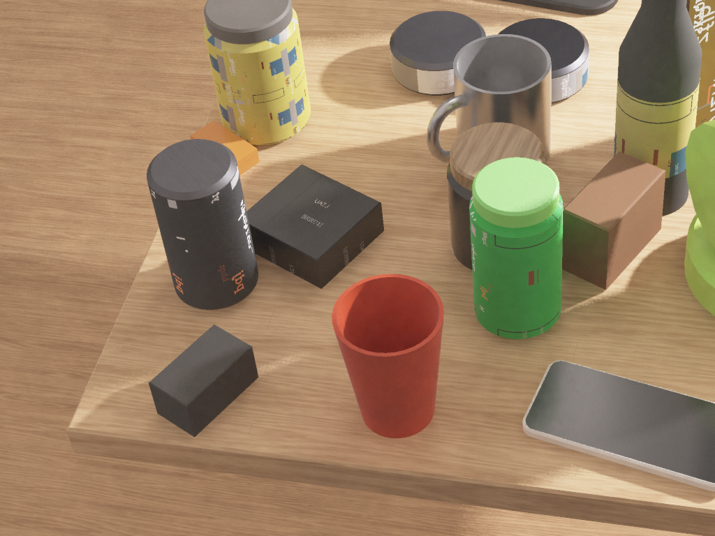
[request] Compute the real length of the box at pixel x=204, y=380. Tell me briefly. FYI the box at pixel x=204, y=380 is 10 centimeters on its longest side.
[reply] It's 10 centimeters long.
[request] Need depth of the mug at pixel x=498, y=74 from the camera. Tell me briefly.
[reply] The depth is 155.9 centimeters.
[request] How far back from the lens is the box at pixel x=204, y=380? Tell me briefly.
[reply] Depth: 131.8 centimeters.
